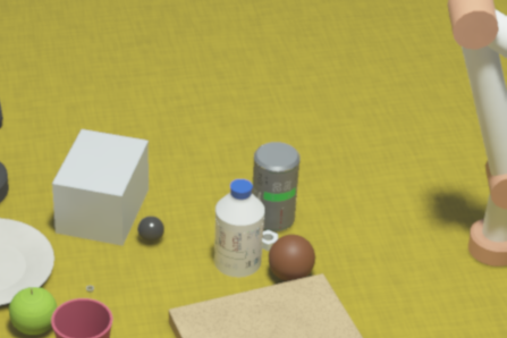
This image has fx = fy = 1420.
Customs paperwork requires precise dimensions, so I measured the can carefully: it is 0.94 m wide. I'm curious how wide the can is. It looks closer to 0.06 m, so I'd double-check that 0.94 m.
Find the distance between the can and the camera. The camera is 2.02 m from the can.
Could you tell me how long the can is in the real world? Somewhere around 0.13 m.
